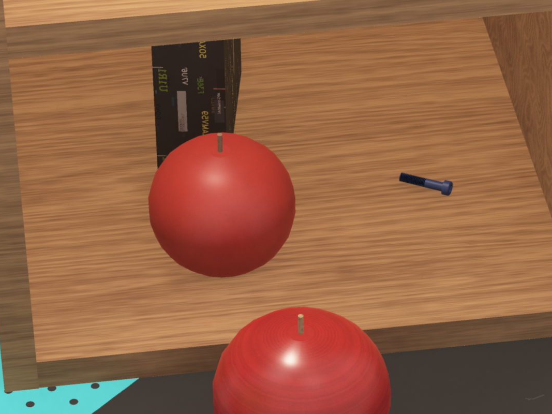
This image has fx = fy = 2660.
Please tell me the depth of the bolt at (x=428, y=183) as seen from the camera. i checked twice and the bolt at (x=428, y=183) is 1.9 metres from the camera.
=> 1.9 metres
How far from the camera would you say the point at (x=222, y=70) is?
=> 1.86 metres
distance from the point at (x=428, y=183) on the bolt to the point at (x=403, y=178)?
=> 0.02 metres
